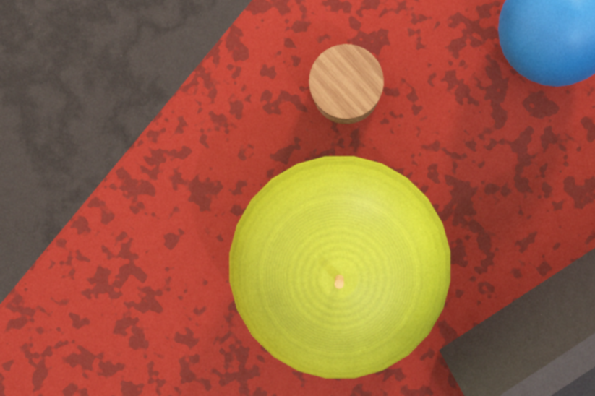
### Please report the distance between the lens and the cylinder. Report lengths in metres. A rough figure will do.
0.25

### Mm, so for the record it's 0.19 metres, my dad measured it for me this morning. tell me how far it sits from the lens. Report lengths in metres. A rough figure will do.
0.19

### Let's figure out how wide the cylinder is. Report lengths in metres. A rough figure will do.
0.02

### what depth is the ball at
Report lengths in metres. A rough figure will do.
0.18

